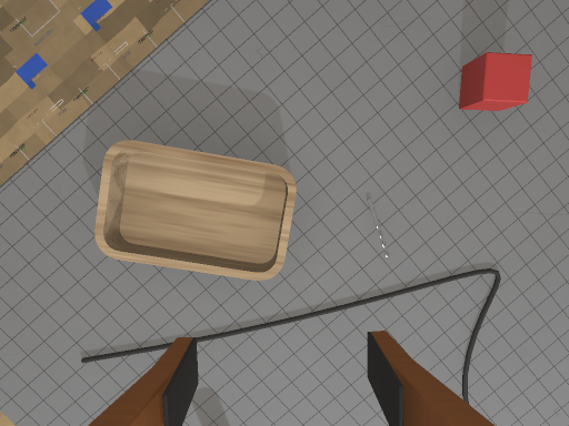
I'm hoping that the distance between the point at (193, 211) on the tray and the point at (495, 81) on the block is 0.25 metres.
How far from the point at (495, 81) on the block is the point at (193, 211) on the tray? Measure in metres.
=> 0.22
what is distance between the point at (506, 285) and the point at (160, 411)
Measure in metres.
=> 0.272
